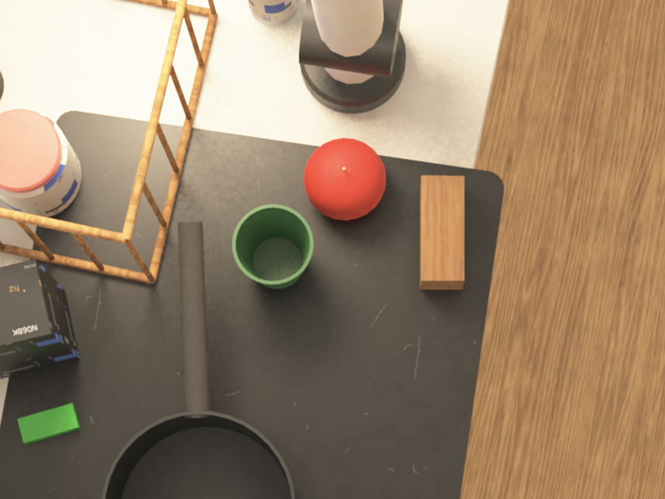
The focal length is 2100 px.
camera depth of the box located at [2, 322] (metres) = 1.78
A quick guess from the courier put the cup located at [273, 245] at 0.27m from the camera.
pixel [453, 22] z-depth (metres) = 2
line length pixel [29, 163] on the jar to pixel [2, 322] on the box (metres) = 0.16
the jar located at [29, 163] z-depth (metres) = 1.86
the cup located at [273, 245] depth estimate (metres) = 1.96
